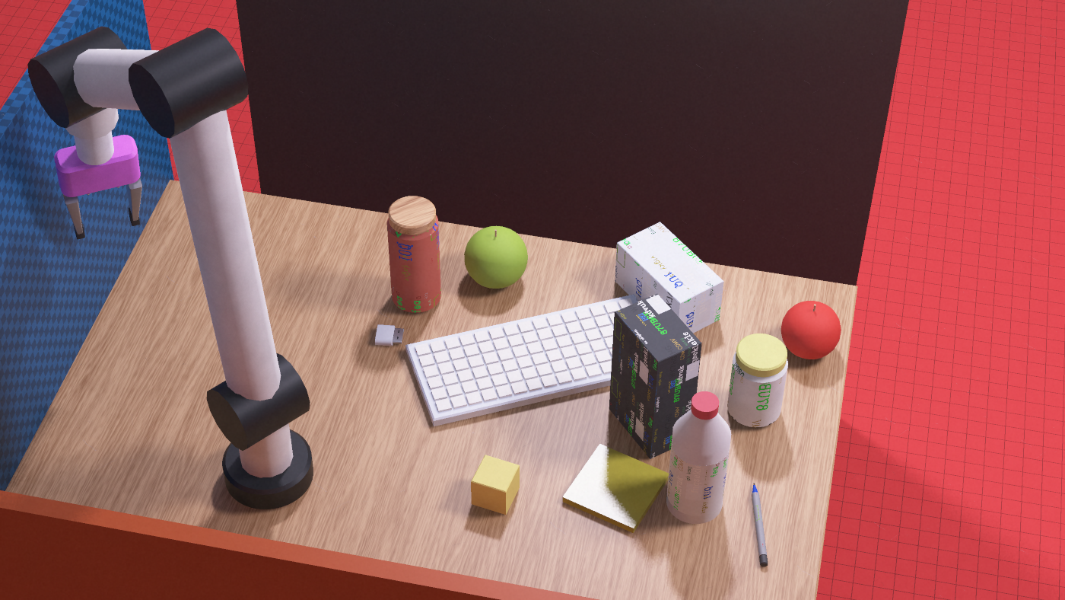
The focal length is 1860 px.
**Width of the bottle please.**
About 0.06 m.

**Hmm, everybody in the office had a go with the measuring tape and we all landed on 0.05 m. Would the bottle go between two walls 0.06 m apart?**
Yes

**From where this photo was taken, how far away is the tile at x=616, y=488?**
That's 1.69 m.

